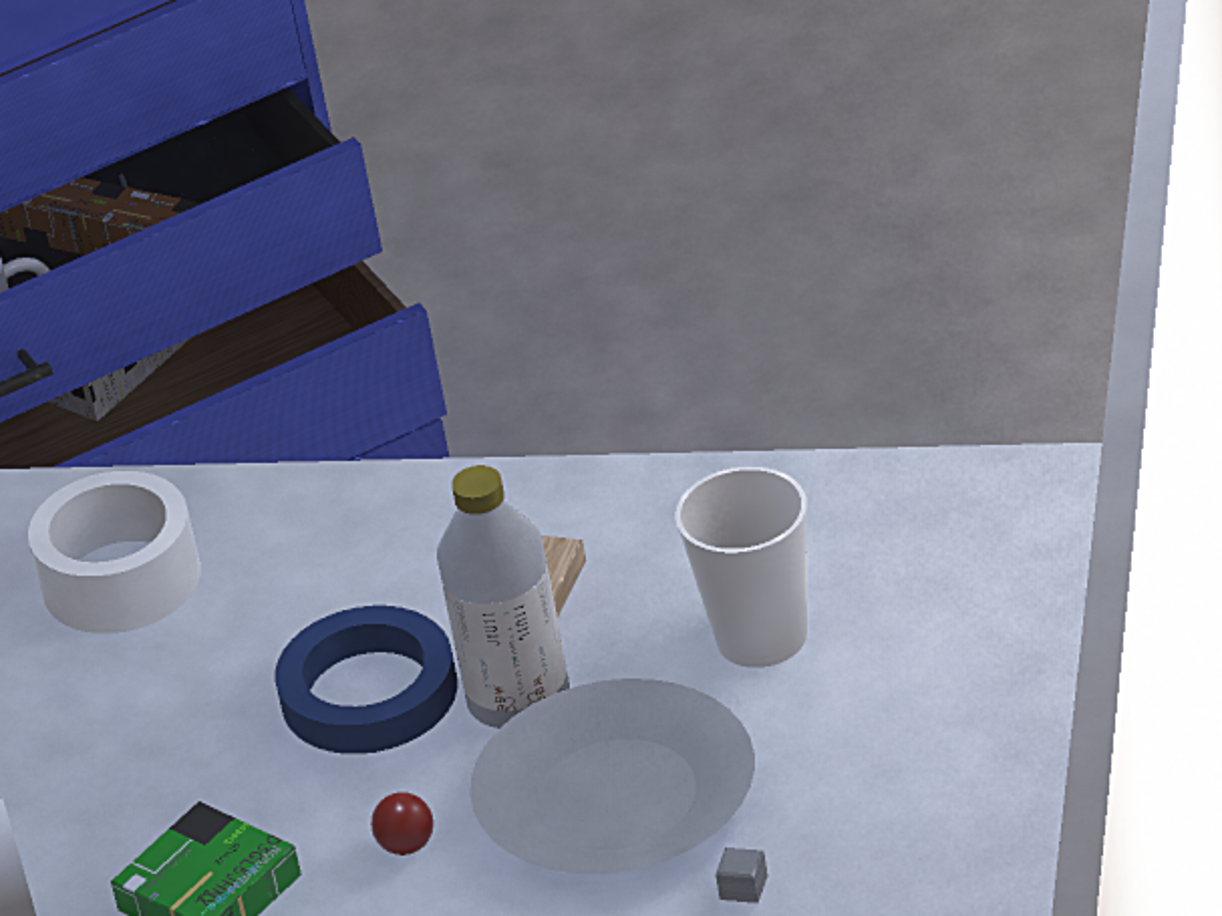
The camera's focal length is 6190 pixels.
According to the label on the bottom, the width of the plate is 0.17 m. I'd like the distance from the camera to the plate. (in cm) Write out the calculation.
Real size = 17.0 cm (your figure)
Edges: (472, 776), (751, 776)
Size in pixels = 751 - 472 = 279 px
Depth = focal length × real size / size in pixels = 6190 × 17.0 / 279 = 377.2 cm
